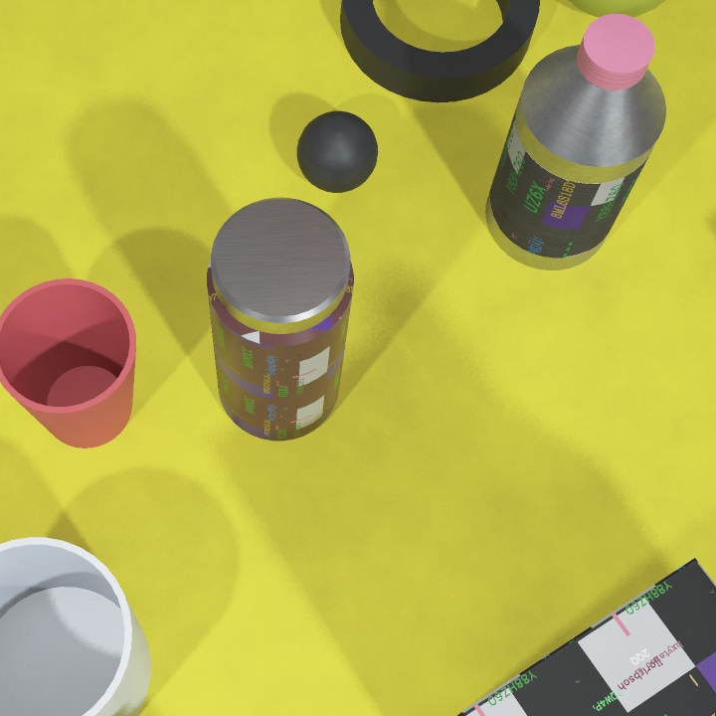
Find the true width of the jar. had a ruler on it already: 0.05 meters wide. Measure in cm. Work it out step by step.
Physical size = 5.0 cm (your figure)
Answer: 5.0 cm
